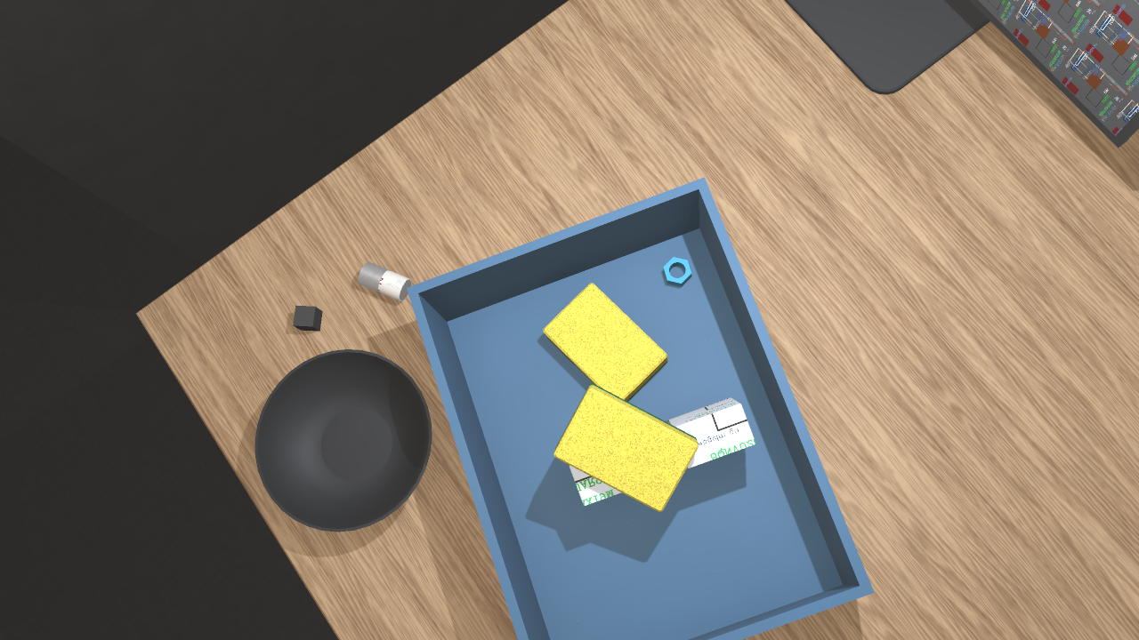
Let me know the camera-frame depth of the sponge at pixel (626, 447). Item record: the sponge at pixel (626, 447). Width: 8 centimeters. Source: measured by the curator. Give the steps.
Actual size ≈ 8.0 cm (your figure)
Edge pixels: (607, 484), (645, 411)
Size in pixels = √((645 − 607)² + (484 − 411)²) = 82 px
Focal length ≈ 1070 px
Depth = focal length × actual size / size in pixels = 1070 × 8.0 / 82 = 104.4 cm
